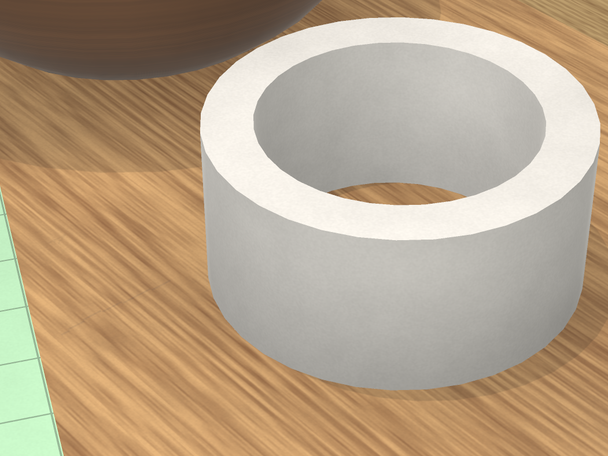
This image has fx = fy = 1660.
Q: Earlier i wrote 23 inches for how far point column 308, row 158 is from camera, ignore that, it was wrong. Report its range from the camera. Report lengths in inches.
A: 18.7
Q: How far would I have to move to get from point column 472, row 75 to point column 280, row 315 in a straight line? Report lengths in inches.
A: 3.7
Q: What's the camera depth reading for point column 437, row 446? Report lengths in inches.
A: 15.9
